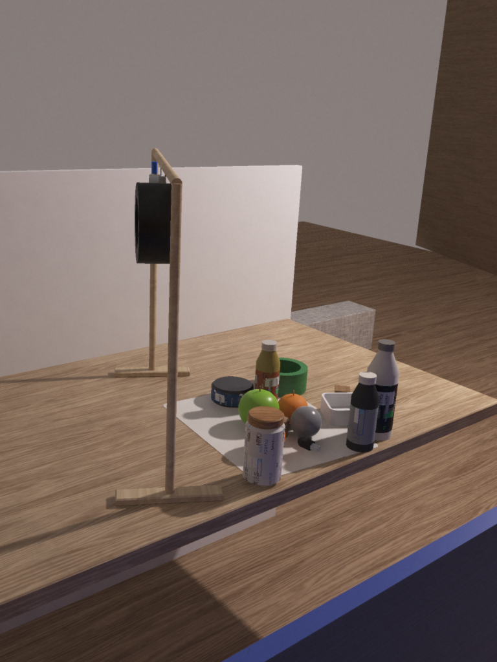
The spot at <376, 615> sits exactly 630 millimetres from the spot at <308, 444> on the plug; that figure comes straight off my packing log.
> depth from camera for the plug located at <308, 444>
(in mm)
1324 millimetres
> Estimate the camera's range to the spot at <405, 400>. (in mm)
1583 millimetres
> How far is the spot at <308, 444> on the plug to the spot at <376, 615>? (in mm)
630 millimetres
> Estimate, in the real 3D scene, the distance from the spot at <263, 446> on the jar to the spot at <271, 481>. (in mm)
68 millimetres
